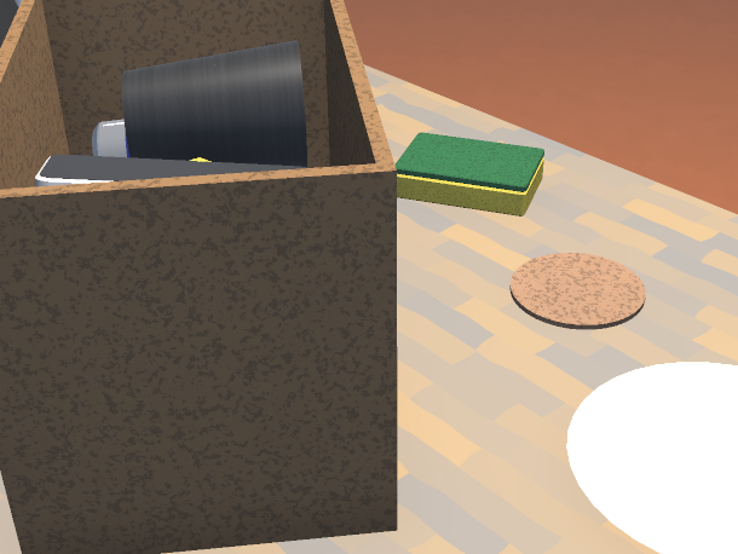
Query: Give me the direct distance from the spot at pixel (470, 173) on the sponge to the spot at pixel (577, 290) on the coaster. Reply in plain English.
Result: I get 16 cm.
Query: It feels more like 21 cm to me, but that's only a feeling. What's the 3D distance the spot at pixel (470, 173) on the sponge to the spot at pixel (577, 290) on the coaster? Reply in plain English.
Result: My estimate is 16 cm.
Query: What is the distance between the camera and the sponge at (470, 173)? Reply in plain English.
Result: Its depth is about 90 cm.
